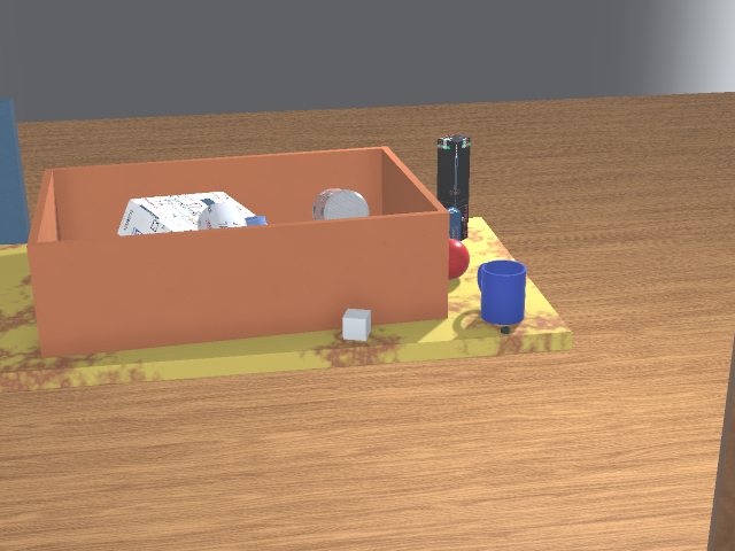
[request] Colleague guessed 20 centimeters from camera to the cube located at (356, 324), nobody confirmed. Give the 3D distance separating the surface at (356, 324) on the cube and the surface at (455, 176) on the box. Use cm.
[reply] 45
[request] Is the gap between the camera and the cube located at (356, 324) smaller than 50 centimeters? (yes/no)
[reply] No.
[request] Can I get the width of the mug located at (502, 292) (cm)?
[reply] 7
